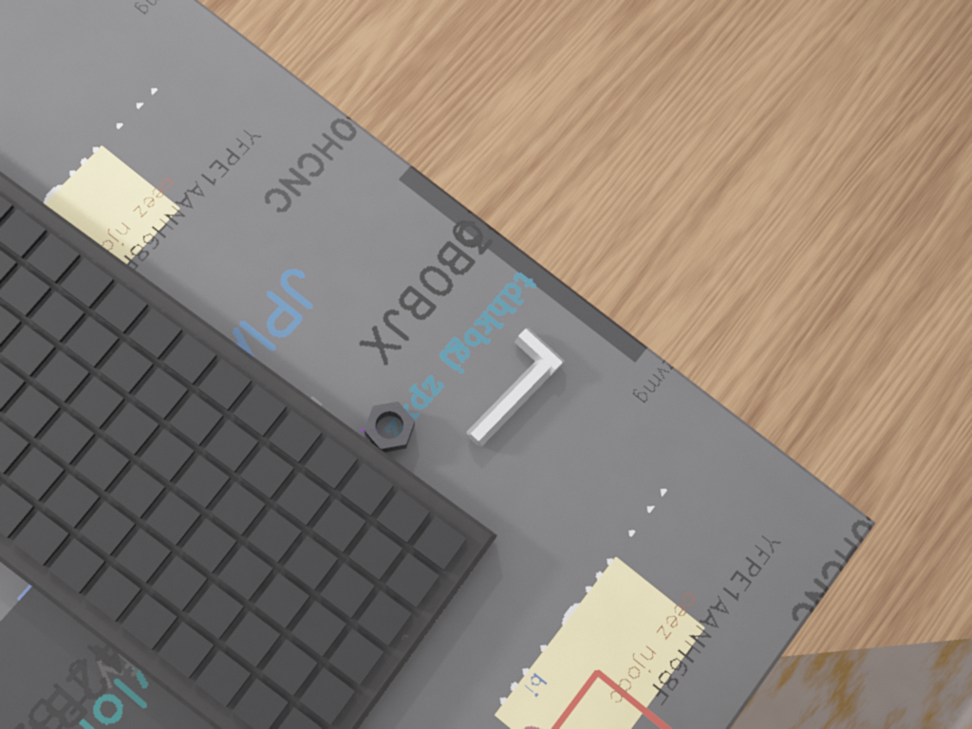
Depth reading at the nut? 21 in
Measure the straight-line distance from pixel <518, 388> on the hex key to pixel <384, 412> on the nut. 2.3 in
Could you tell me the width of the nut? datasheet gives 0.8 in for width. 0.8 in
